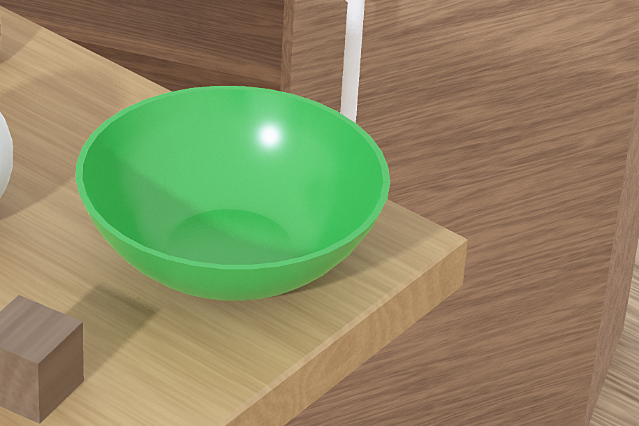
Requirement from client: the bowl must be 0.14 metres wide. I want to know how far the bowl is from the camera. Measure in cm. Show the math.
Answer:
Actual size ≈ 13.1 cm
Endpoints: (79, 193), (387, 193)
Size in the image = 387 - 79 = 308 px
Focal length ≈ 2390 px
Depth = focal length × actual size / size in the image = 2390 × 13.1 / 308 = 101.7 cm
